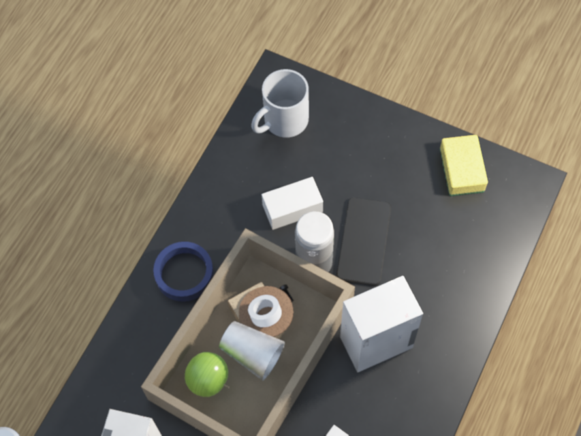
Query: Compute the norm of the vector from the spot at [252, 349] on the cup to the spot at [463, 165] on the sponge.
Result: 0.48 m.
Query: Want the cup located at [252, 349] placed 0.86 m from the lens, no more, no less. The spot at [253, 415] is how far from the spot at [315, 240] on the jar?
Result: 0.29 m.
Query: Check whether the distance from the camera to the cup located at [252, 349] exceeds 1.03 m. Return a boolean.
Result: True
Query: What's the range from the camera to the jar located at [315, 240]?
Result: 1.57 m.
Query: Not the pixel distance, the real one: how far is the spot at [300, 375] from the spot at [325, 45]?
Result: 1.5 m.
